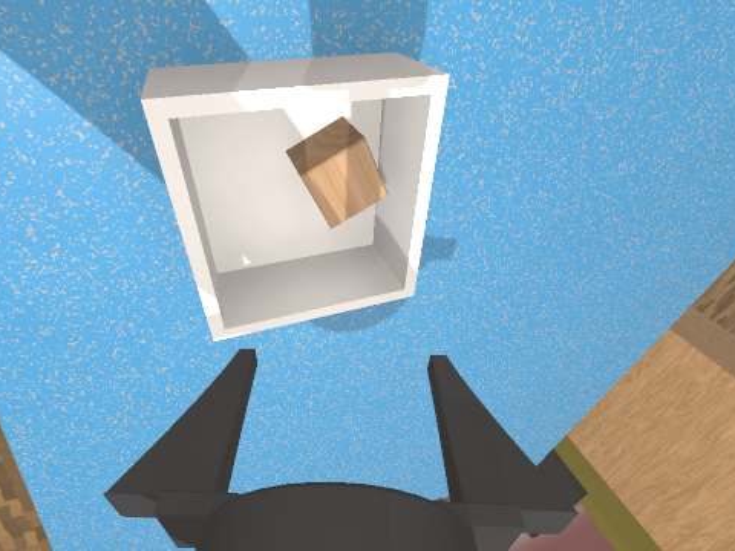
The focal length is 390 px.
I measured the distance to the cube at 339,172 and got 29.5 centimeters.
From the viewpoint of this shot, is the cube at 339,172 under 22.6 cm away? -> No.
